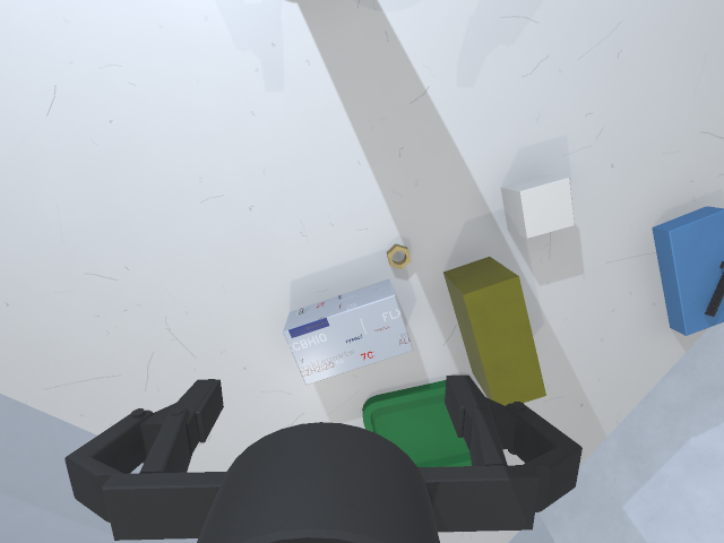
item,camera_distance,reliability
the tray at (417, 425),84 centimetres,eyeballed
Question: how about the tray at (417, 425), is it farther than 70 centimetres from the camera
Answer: No.

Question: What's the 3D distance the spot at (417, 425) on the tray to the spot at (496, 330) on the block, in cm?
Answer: 16 centimetres.

